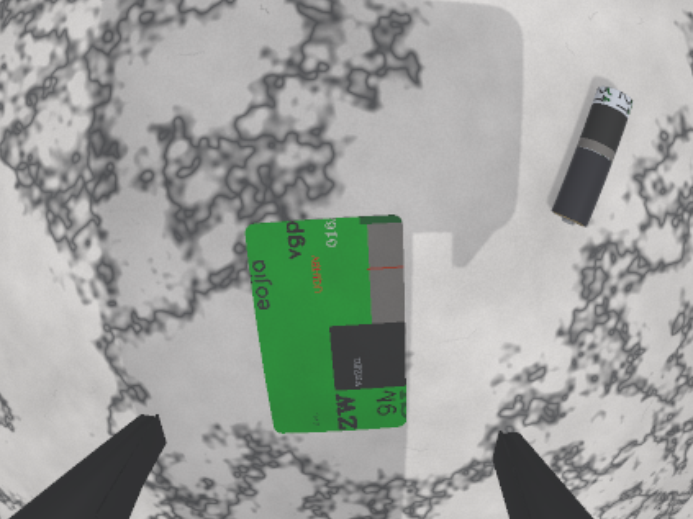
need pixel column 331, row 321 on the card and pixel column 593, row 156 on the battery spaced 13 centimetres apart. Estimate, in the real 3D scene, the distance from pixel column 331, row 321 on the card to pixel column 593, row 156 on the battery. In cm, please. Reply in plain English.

The direct distance between pixel column 331, row 321 on the card and pixel column 593, row 156 on the battery works out to 10.9 centimetres.

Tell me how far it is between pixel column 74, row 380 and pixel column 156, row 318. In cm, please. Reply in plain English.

The segment joining pixel column 74, row 380 and pixel column 156, row 318 has a length of 5.7 centimetres.

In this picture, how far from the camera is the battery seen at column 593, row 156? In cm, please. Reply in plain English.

The z-distance from the camera to the battery seen at column 593, row 156 is 13.1 centimetres.

